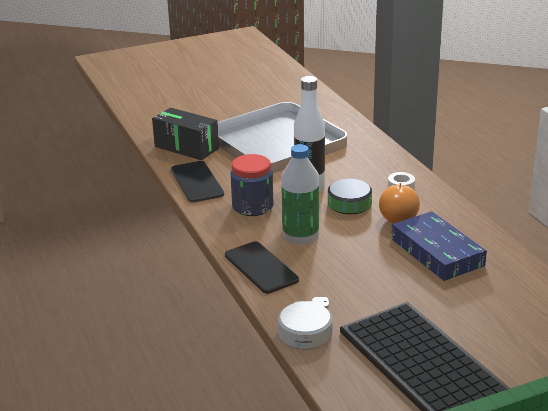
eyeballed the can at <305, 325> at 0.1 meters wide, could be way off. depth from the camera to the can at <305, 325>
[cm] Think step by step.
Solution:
Actual size ≈ 8.3 cm
Edge pixels: (278, 325), (332, 325)
Apparent size = 332 - 278 = 54 px
Focal length ≈ 980 px
Distance from the camera = focal length · actual size / apparent size = 980 · 8.3 / 54 = 150.6 cm
